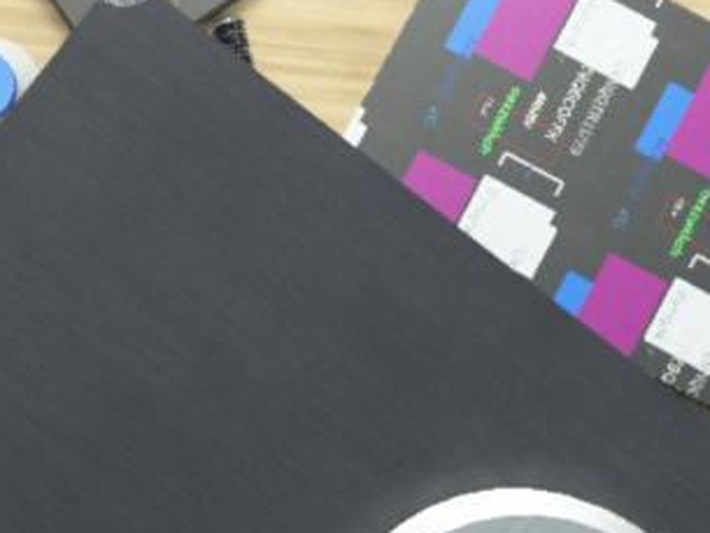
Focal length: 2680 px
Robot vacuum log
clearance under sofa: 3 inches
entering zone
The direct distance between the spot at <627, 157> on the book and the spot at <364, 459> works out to 23 inches.
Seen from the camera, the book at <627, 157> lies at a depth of 45 inches.
